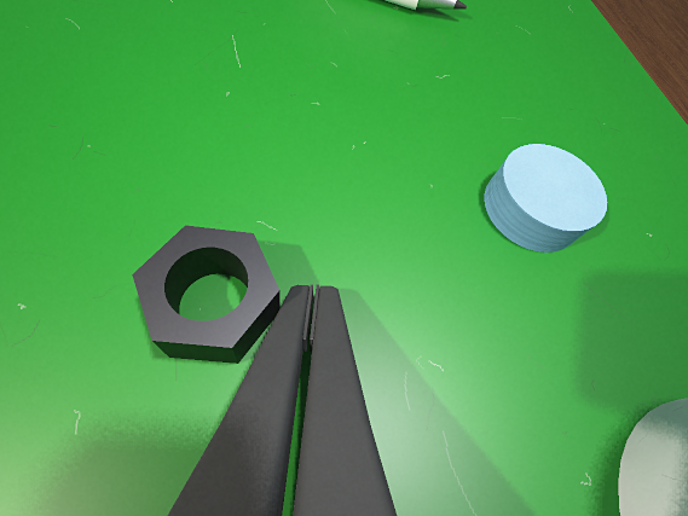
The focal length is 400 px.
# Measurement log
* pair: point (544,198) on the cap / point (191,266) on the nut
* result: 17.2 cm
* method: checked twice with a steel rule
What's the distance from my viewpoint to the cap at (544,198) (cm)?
Around 20.1 cm.
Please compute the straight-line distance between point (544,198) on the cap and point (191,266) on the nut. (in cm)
17.2 cm.
